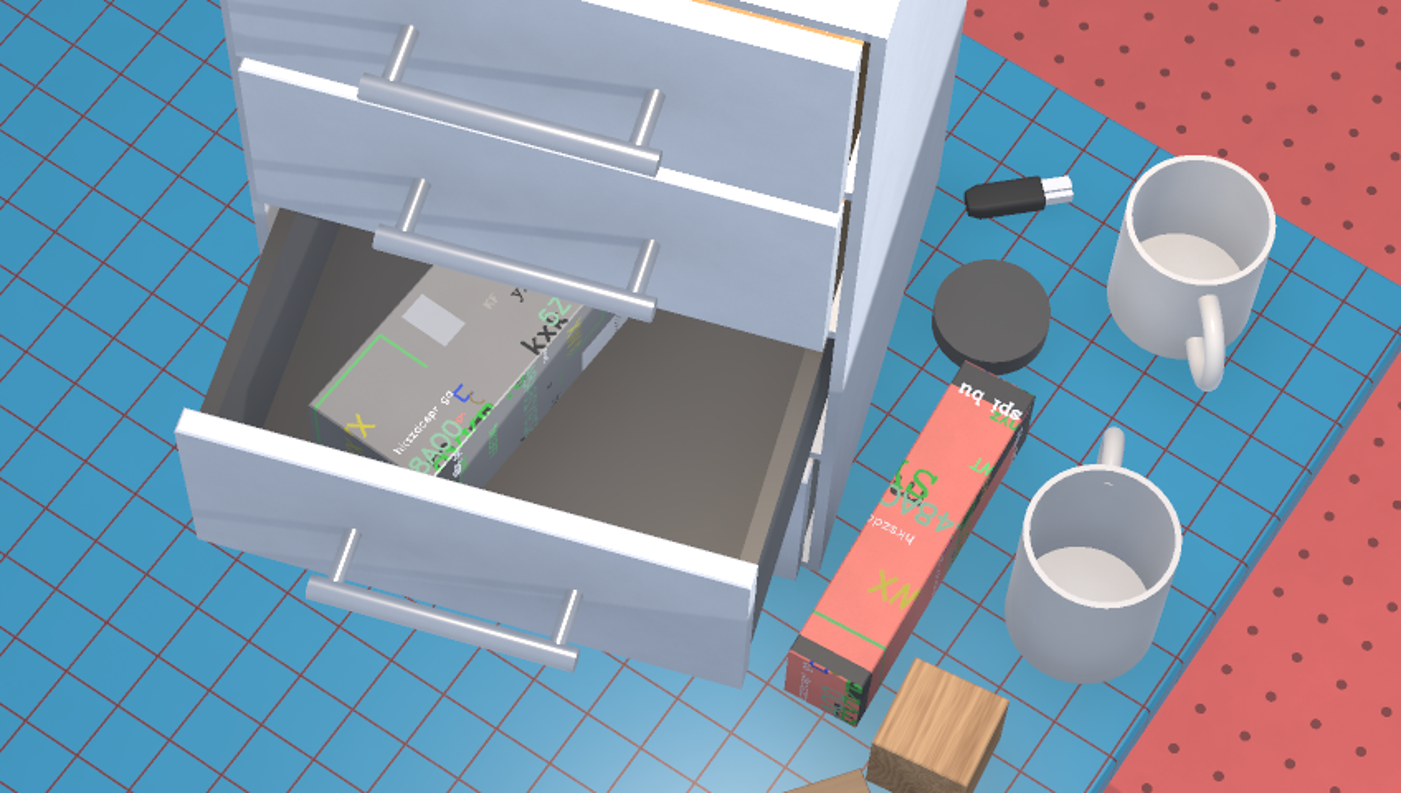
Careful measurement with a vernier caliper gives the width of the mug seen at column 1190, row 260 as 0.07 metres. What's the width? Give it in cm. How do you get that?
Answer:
True size ≈ 7.0 cm (given)
Answer: 7.0 cm
